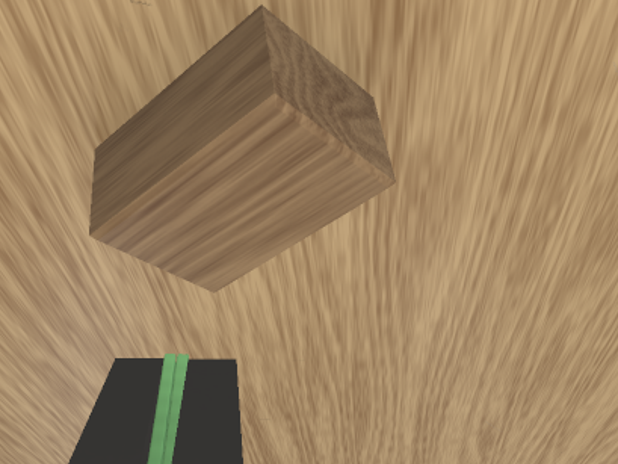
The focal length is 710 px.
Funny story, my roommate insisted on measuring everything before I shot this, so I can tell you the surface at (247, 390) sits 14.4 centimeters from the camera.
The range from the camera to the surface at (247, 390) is 14.4 centimeters.
